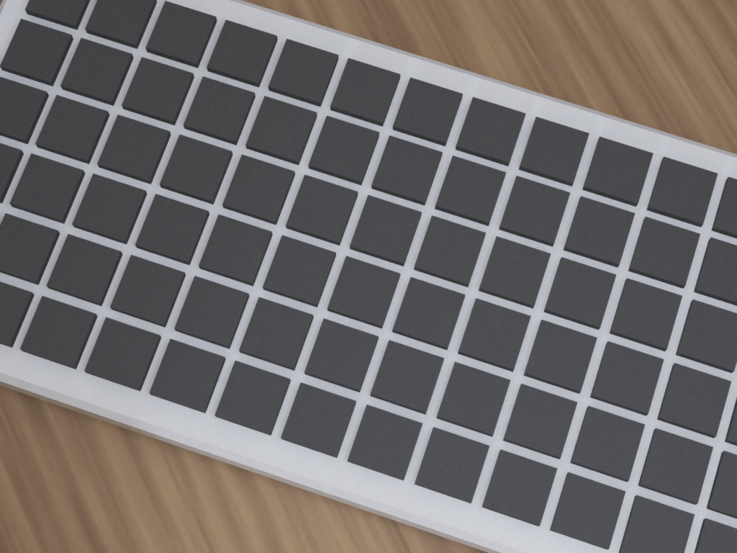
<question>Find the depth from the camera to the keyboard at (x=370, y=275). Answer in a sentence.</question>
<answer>I'd estimate 398 millimetres.</answer>
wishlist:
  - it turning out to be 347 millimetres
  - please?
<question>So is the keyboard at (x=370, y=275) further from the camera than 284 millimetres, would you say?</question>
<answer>Yes.</answer>
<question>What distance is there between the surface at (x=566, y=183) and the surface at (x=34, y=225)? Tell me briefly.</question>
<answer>Straight line: 151 millimetres.</answer>
